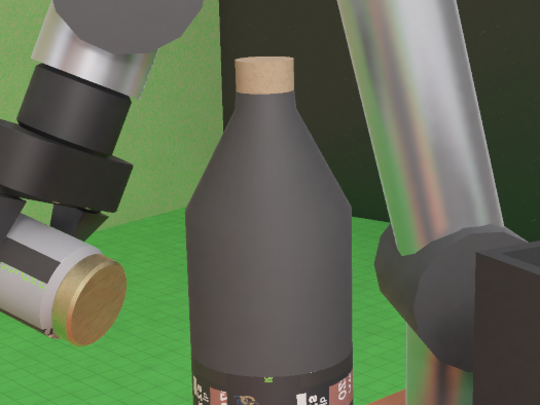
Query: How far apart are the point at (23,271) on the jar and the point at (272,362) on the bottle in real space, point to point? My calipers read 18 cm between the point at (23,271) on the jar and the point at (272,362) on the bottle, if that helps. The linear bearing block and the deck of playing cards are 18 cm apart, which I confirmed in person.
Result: You said it's 18 cm.
